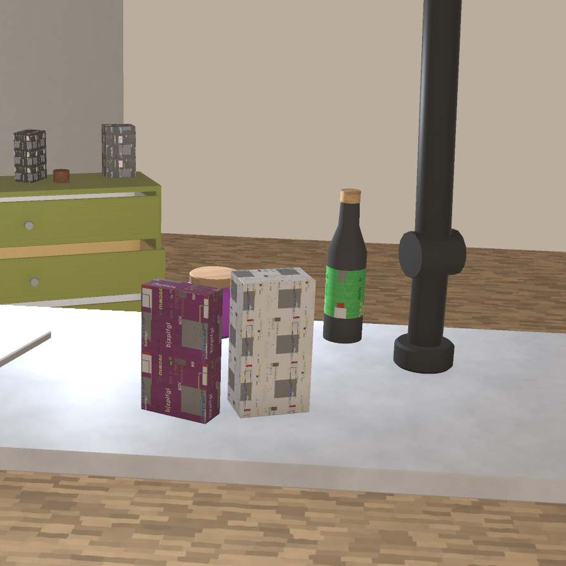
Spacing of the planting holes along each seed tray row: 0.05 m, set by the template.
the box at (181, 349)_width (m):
0.1
